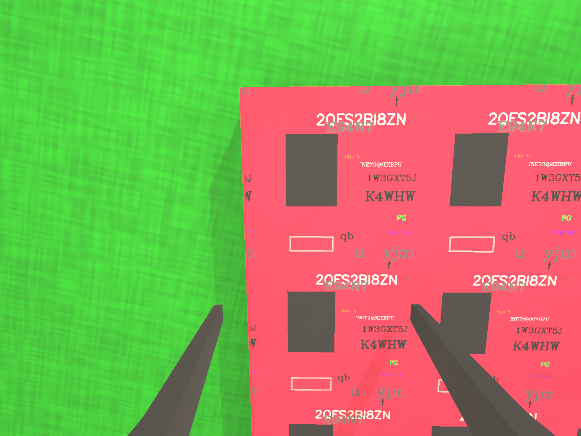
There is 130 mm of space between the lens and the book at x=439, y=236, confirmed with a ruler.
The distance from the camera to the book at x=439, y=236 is 130 mm.
